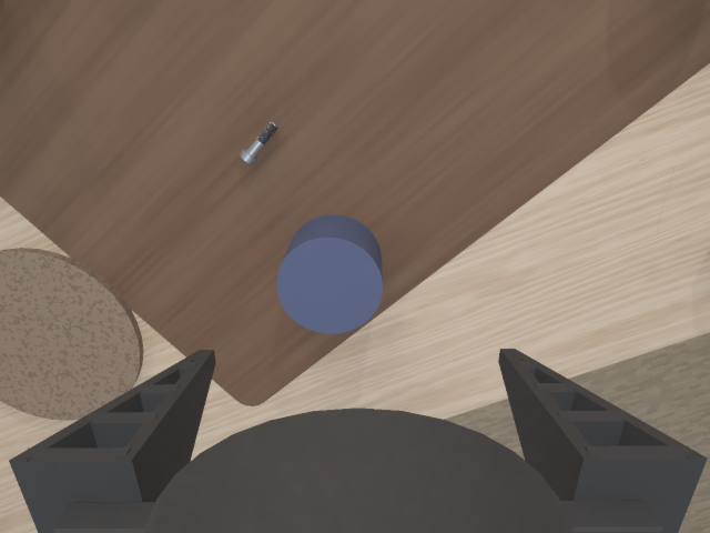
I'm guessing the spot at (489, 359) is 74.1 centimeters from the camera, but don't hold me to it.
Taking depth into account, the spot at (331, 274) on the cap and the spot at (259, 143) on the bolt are 5.5 centimeters apart.
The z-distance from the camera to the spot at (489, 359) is 23 centimeters.
